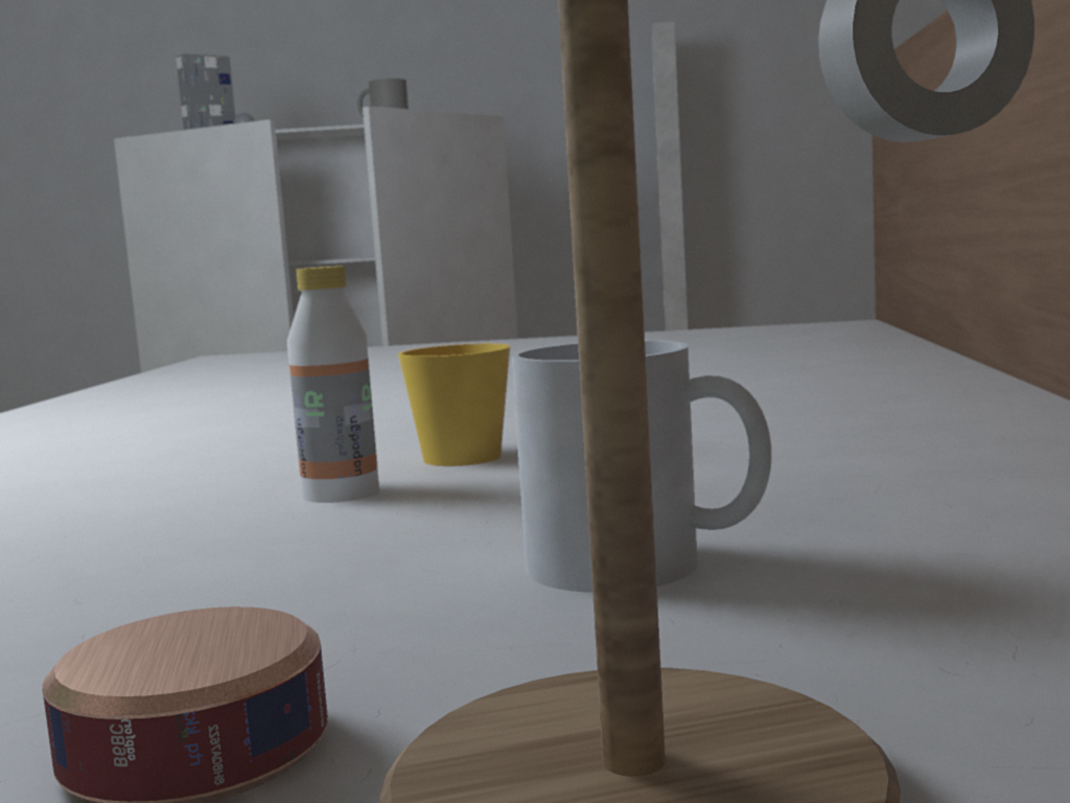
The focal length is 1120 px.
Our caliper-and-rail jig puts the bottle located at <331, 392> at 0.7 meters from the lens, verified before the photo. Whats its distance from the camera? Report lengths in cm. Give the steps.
Depth = 70.0 cm (given)
There's nothing to calculate: the depth is 70.0 cm.
